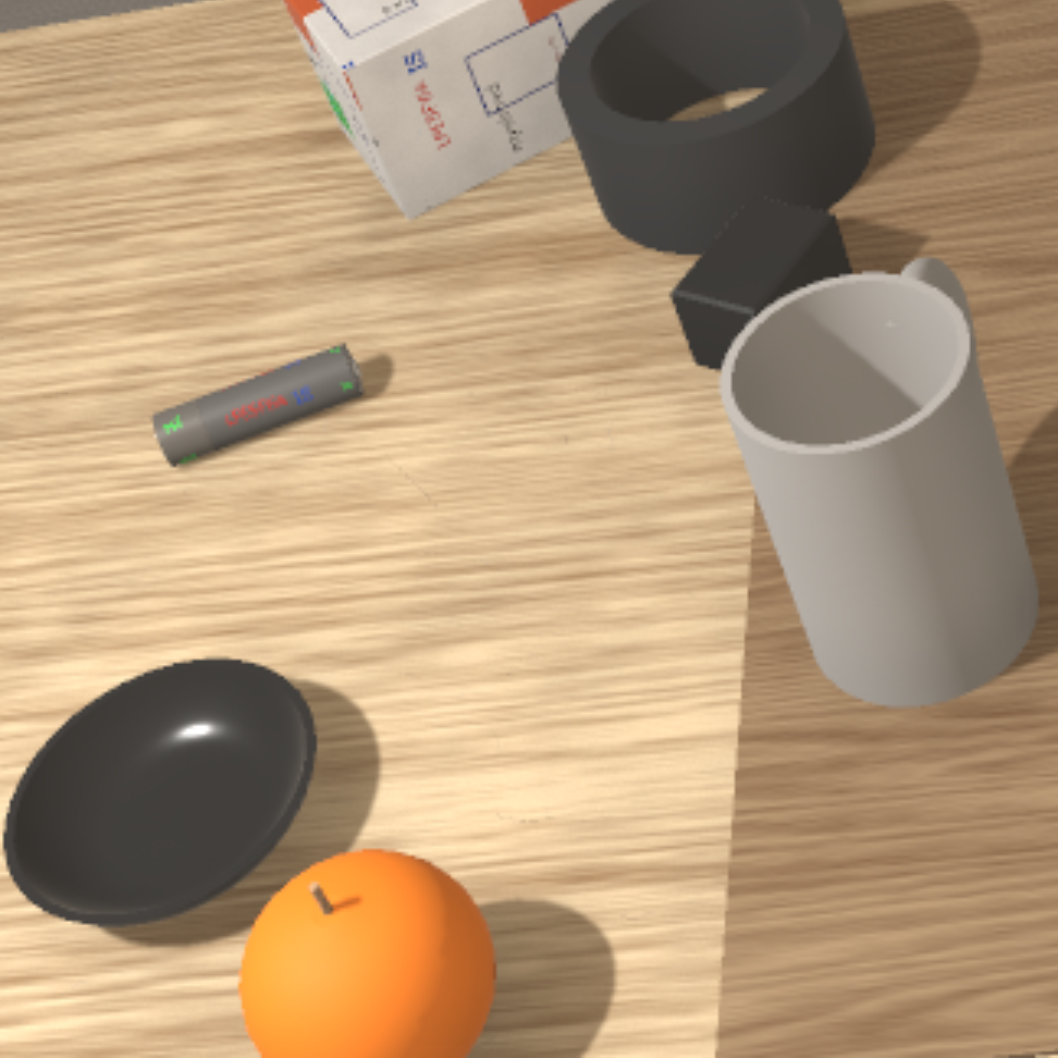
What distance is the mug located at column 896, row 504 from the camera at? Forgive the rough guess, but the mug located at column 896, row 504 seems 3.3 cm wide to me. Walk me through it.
Real span ≈ 6.4 cm
Edge pixels: (765, 520), (1003, 462)
Apparent span = √((1003 − 765)² + (520 − 462)²) = 245 px
Focal length ≈ 2670 px
Distance from the camera = focal length × real span ÷ apparent span = 2670 × 6.4 ÷ 245 = 69.7 cm
